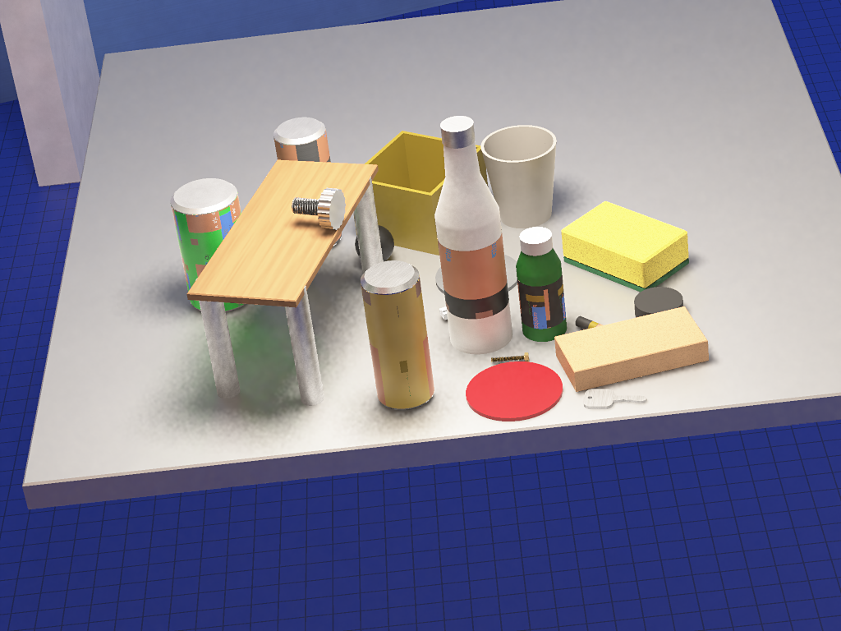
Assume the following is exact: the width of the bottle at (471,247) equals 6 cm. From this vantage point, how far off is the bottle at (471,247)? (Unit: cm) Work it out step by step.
Actual size = 6.0 cm (from the question)
Edges: (438, 238), (501, 231)
Size in pixels = sqrt((501 - 438)^2 + (238 - 231)^2) = 63 px
Focal length ≈ 2210 px
Distance from the camera = focal length * actual size / size in pixels = 2210 * 6.0 / 63 = 210.5 cm
